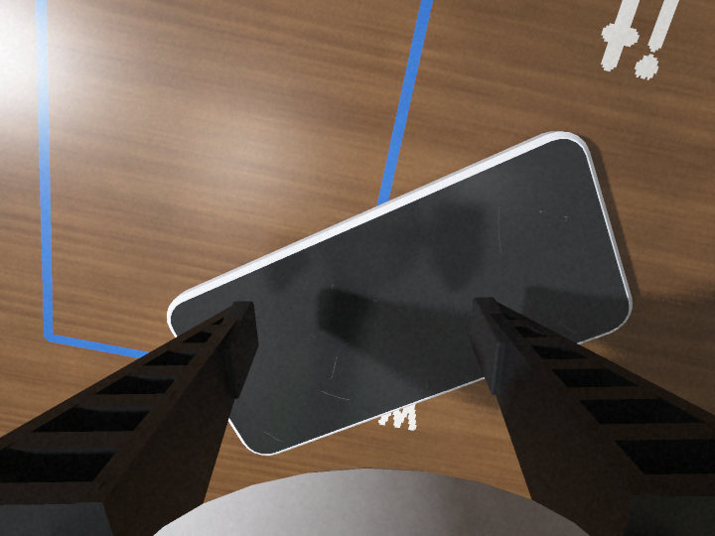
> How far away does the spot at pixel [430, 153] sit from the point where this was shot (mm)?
Roughly 145 mm from the viewpoint.
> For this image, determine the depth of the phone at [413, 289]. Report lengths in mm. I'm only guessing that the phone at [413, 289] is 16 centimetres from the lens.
152 mm.
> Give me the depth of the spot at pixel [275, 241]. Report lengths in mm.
The camera is 156 mm from the spot at pixel [275, 241].
